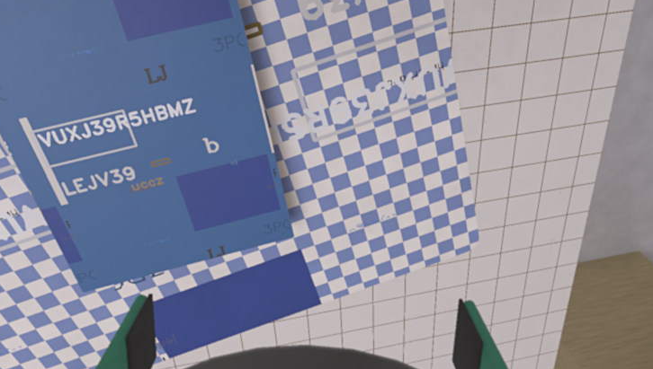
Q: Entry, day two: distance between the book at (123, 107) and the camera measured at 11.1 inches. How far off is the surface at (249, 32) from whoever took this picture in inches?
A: ~11.5 inches
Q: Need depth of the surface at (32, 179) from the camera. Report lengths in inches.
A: ~11.4 inches
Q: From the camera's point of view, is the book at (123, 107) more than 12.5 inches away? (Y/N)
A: N
